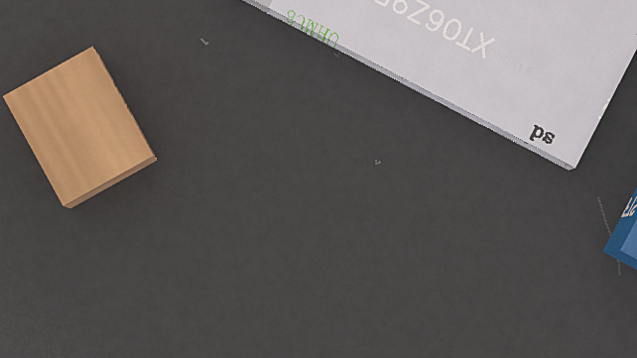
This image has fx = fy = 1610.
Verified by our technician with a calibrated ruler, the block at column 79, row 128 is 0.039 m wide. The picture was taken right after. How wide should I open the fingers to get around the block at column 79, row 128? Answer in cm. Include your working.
Physical size ≈ 3.9 cm (given)
Answer: 3.9 cm
